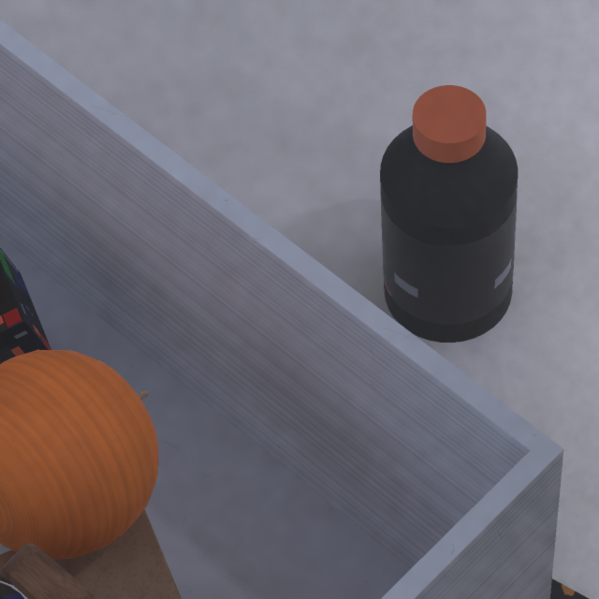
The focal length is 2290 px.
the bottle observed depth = 94 cm
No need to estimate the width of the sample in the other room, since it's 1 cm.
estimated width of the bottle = 6 cm
